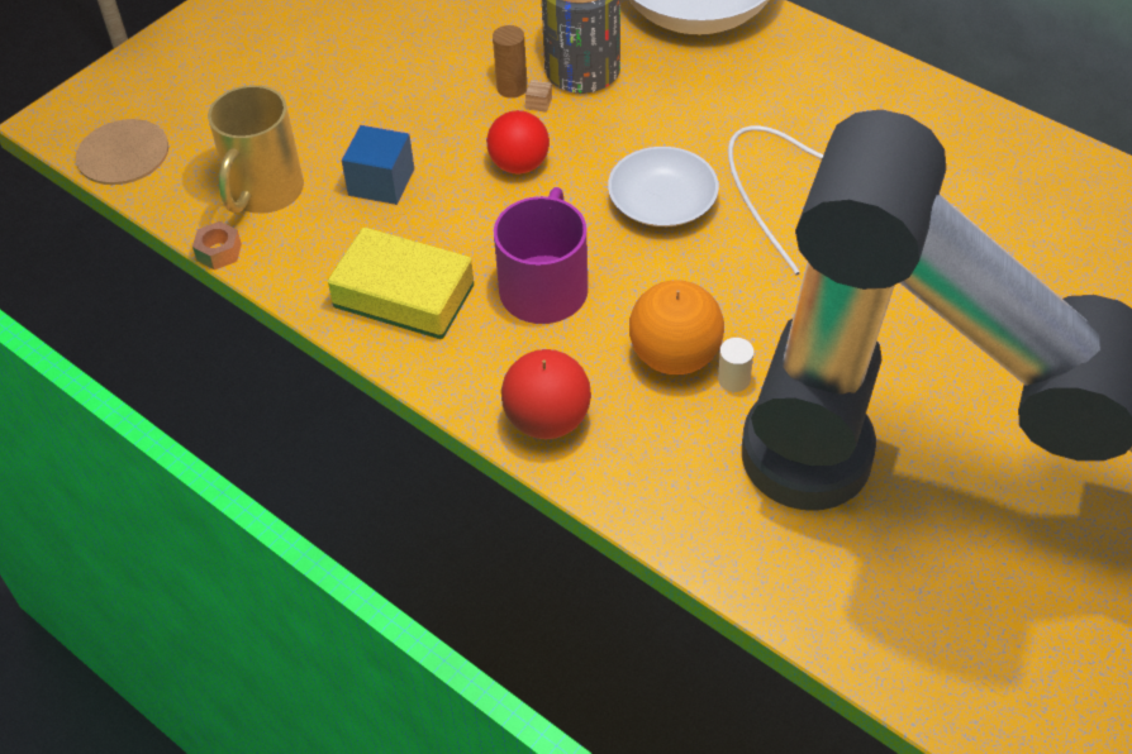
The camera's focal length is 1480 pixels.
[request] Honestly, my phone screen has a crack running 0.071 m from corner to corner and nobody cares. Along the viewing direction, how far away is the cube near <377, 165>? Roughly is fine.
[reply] roughly 1.4 m
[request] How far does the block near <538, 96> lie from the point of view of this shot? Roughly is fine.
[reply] roughly 1.5 m
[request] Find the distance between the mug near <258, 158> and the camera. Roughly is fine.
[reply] roughly 1.4 m
